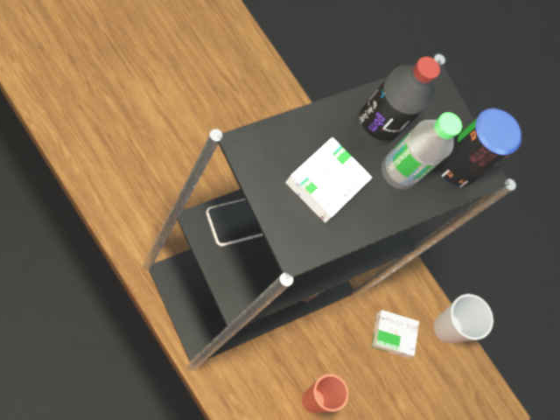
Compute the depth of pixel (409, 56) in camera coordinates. 113.6 inches
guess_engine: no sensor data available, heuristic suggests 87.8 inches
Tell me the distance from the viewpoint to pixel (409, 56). 113.6 inches
